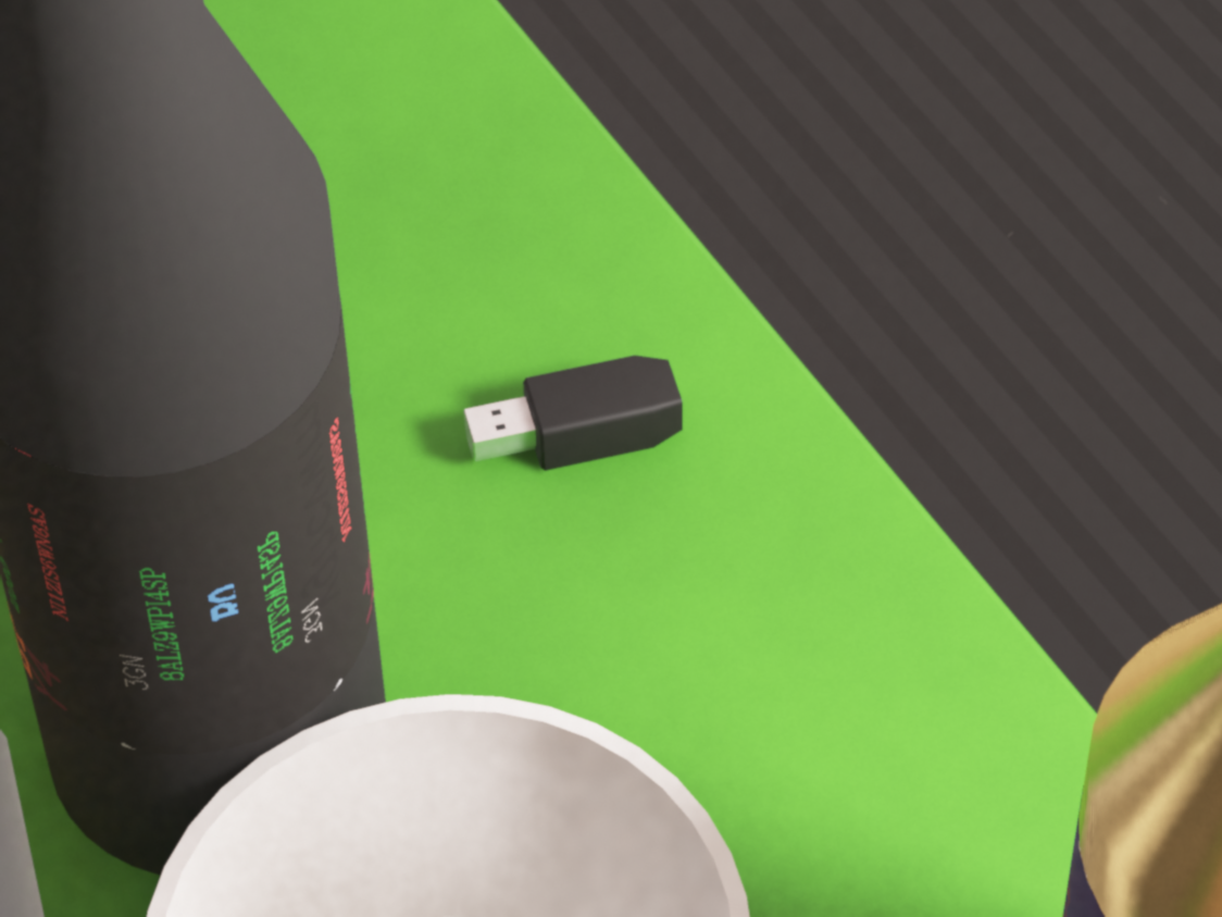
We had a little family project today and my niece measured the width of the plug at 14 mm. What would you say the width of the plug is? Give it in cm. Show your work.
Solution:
Real size = 1.4 cm (your figure)
So the width is 1.4 cm.
